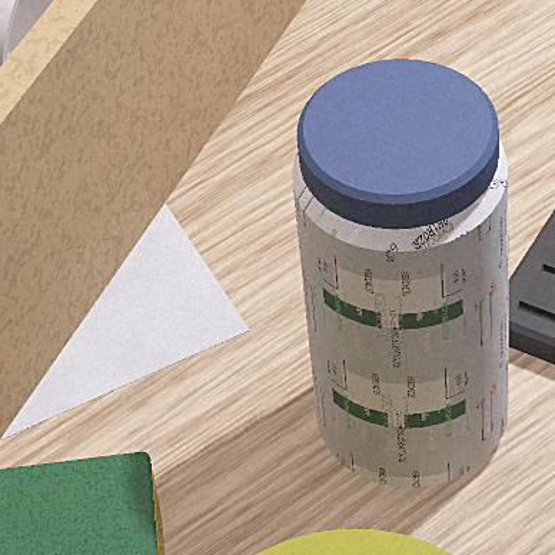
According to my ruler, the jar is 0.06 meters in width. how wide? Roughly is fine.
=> 0.06 meters.
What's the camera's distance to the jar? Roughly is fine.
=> About 0.66 meters.
